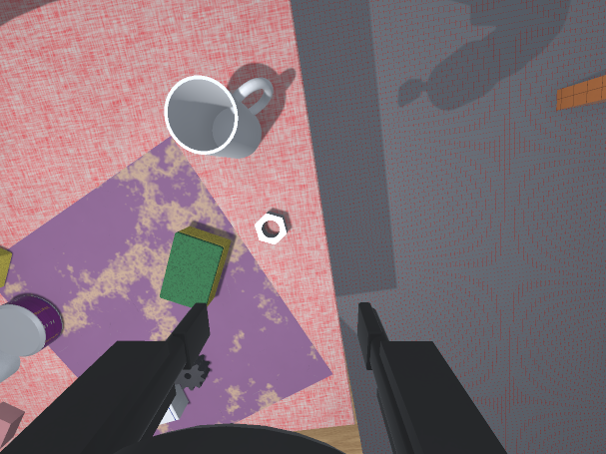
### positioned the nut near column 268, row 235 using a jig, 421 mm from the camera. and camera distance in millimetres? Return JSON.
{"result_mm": 421}

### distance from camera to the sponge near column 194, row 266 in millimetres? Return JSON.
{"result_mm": 405}

